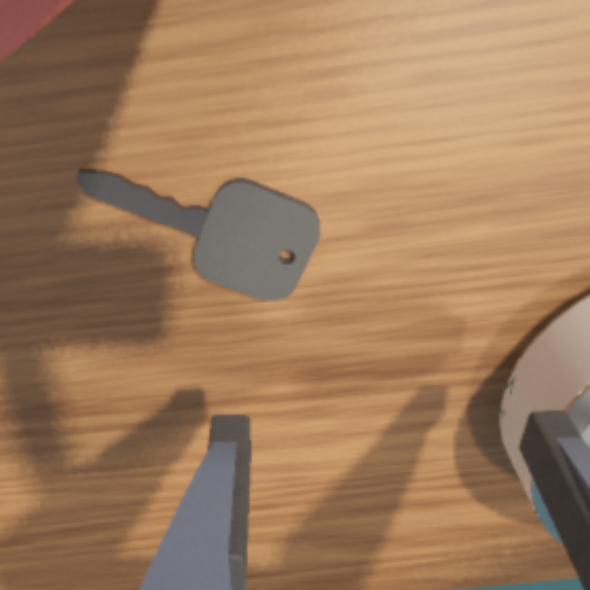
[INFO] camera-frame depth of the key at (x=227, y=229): 15 centimetres
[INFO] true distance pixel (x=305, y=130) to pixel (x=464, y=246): 5 centimetres
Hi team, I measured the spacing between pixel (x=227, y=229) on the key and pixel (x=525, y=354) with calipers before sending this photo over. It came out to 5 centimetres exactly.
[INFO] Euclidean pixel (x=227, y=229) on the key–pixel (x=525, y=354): 5 centimetres
